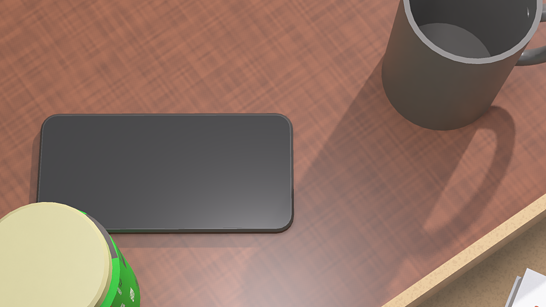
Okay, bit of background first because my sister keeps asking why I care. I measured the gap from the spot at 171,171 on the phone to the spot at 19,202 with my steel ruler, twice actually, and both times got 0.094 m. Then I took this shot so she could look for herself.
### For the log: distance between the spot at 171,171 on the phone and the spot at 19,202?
0.094 m.

